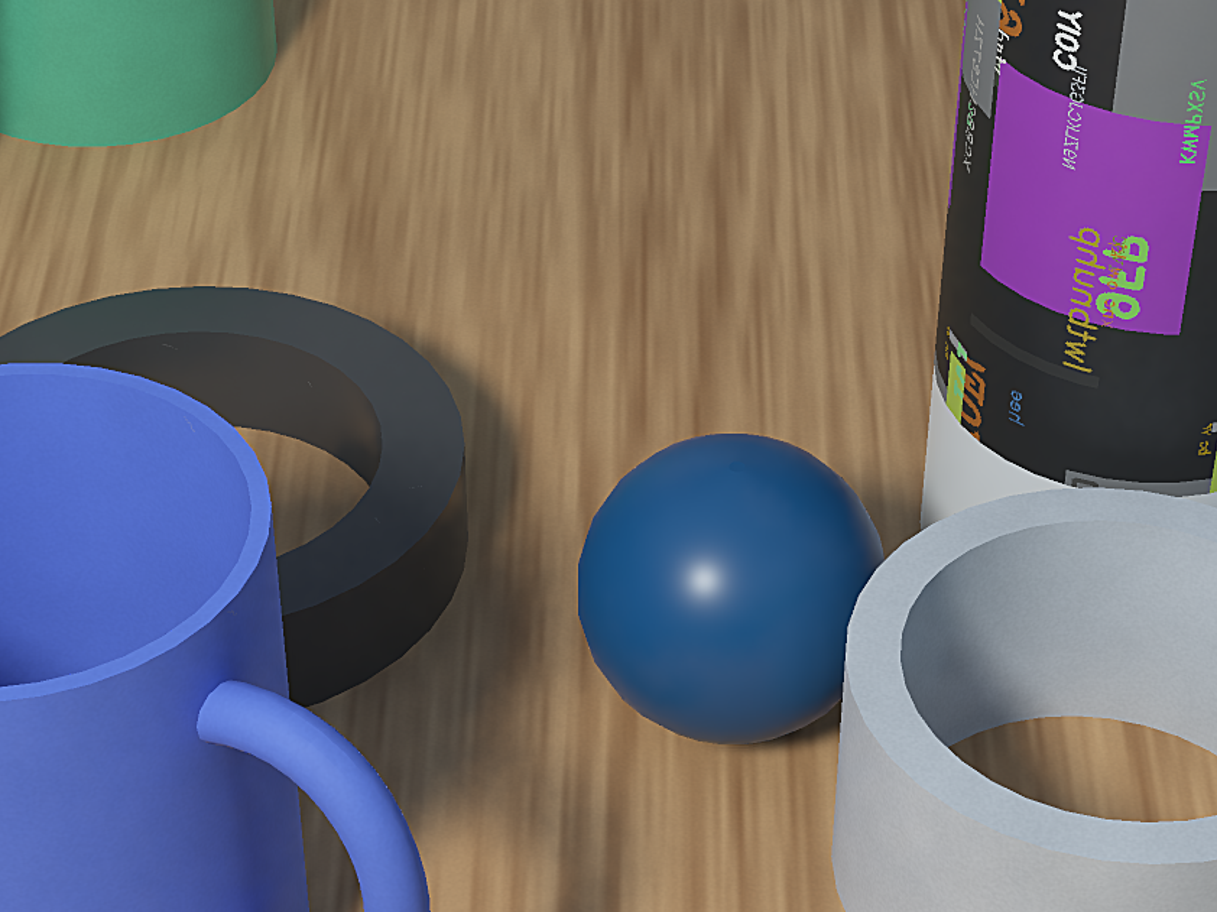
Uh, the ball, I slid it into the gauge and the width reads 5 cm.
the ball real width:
5 cm
